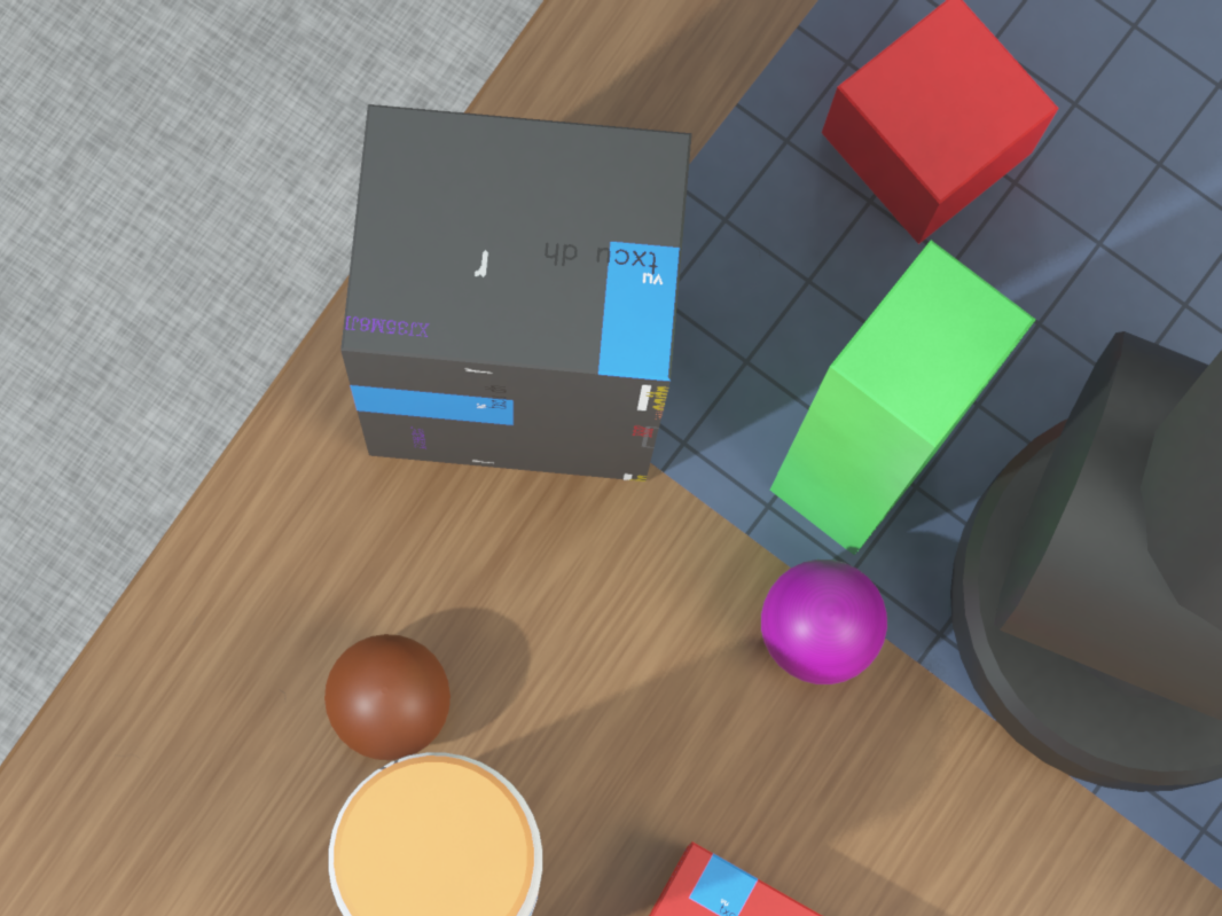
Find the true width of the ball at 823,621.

0.039 m.

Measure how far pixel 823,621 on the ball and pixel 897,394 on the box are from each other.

0.151 m.

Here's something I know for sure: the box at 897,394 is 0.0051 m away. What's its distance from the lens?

About 0.752 m, going by the photo. Is 0.0051 m a typo?

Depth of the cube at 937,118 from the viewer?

0.907 m.

